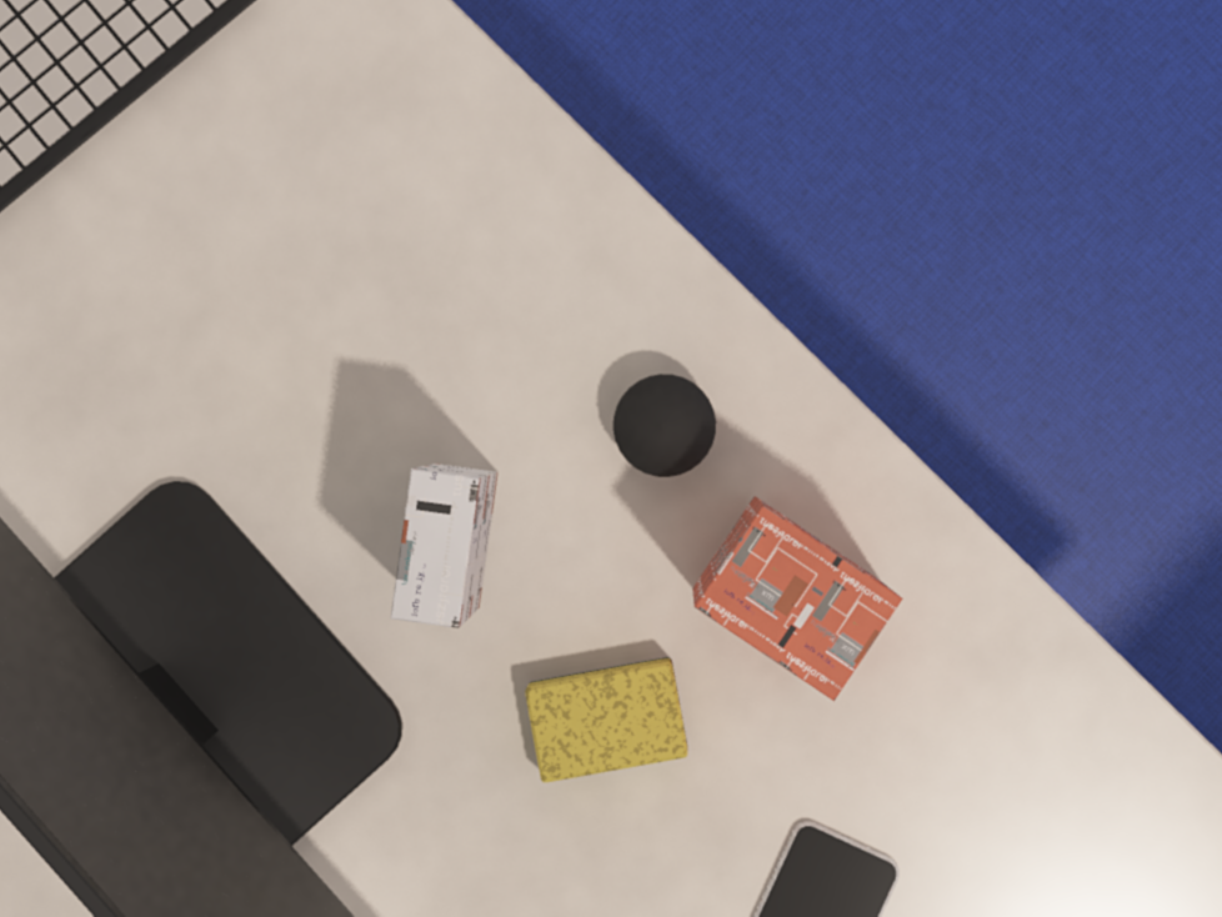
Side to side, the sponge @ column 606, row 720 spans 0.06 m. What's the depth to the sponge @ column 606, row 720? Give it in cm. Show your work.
True size ≈ 6.0 cm (as stated)
Endpoints: (597, 669), (615, 770)
Apparent size = √((615 - 597)² + (770 - 669)²) = 103 px
Focal length ≈ 2790 px
Distance = focal length · true size / apparent size = 2790 · 6.0 / 103 = 162.5 cm
